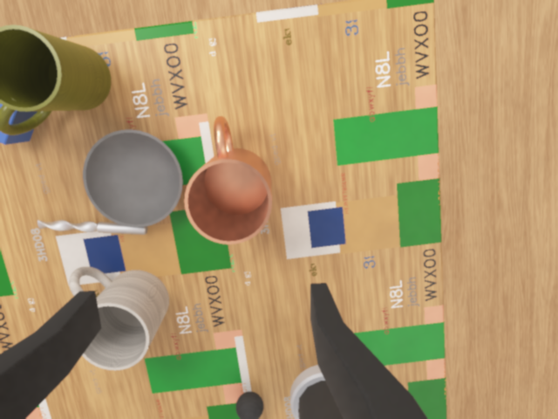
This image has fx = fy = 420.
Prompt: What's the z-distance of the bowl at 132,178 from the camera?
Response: 464 millimetres

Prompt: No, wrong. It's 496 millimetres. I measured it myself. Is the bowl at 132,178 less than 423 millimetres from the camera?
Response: no

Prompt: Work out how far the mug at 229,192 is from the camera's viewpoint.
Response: 502 millimetres

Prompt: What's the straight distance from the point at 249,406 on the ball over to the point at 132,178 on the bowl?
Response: 324 millimetres

